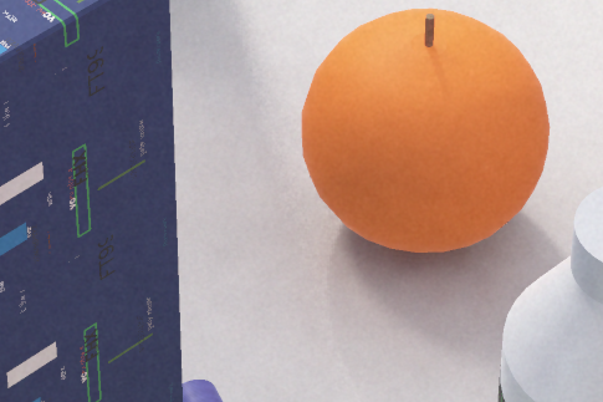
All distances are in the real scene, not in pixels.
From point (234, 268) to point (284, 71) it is 0.09 m.
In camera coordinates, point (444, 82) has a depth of 0.82 m.
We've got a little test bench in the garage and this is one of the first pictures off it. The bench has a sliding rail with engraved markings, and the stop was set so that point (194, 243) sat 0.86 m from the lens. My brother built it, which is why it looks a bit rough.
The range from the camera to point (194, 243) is 0.86 m.
